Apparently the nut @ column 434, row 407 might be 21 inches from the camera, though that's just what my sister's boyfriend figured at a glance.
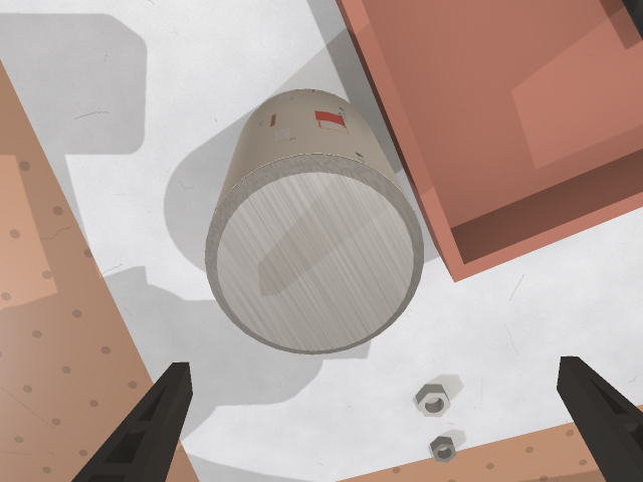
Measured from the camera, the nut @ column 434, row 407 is 14 inches away.
